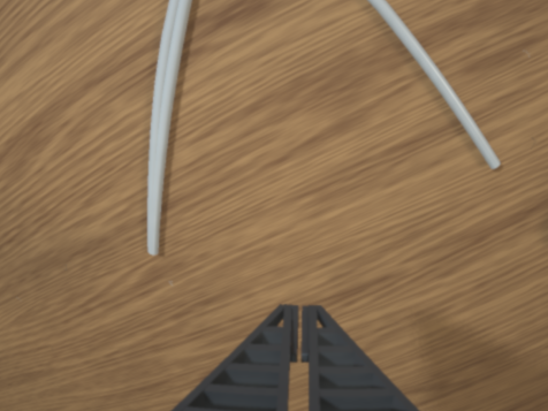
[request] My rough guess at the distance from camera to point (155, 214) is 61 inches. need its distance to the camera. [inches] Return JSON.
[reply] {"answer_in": 10}
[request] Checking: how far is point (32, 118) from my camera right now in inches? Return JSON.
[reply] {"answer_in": 9.4}
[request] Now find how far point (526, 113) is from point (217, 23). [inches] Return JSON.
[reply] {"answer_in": 6.9}
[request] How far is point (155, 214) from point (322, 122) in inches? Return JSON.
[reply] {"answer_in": 4.4}
